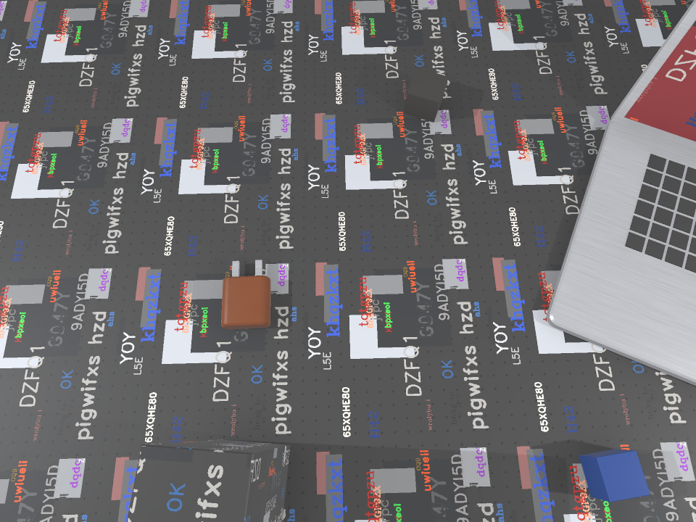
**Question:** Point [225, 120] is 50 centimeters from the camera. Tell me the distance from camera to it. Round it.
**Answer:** 50 centimeters

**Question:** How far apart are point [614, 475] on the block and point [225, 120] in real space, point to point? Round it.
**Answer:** 46 centimeters

